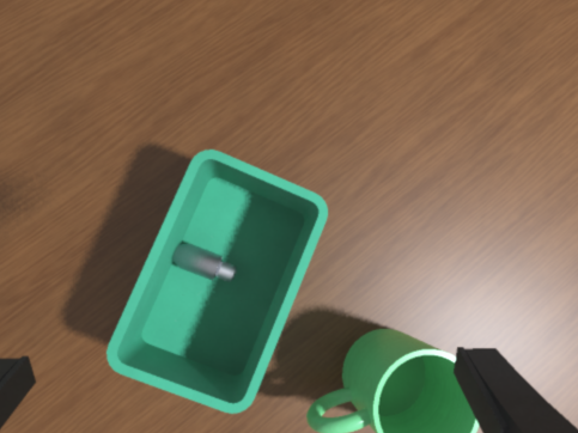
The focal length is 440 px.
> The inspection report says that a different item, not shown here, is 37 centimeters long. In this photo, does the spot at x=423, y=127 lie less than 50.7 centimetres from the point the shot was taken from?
yes
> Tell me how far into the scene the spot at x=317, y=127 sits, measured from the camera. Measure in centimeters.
It's roughly 35.7 centimetres from the lens.
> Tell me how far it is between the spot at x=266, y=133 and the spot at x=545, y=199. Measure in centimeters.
Just about 24.4 centimetres.
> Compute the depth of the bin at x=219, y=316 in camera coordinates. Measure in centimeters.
I'd say 33.3 centimetres.
